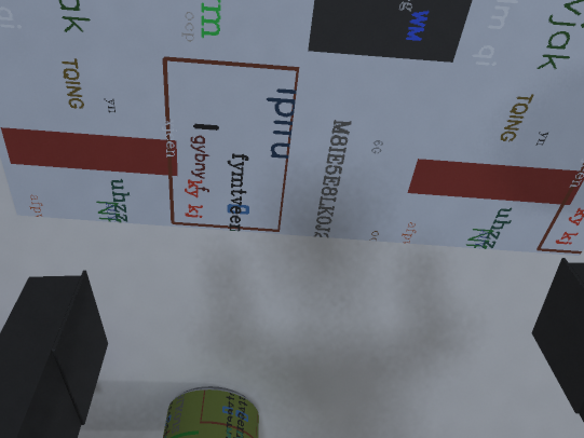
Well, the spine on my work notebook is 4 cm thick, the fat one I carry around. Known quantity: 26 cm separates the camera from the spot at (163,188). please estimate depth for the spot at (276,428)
41.6 cm.

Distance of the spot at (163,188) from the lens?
26 cm.

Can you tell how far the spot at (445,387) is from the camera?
37.9 cm.

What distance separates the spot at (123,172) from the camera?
25.3 cm.

